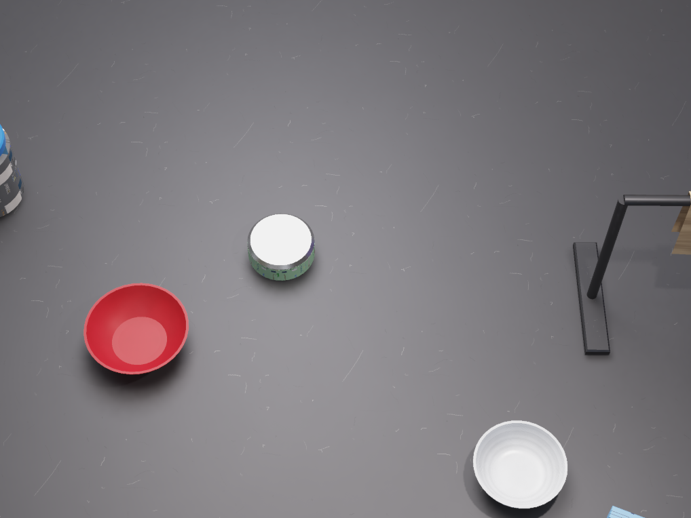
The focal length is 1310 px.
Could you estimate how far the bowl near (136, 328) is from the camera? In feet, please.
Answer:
5.3 feet
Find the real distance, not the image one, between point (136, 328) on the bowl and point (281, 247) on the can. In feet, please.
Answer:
0.7 feet
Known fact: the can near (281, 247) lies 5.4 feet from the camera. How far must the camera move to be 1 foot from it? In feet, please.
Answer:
4.4 feet
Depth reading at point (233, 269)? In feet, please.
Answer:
5.5 feet
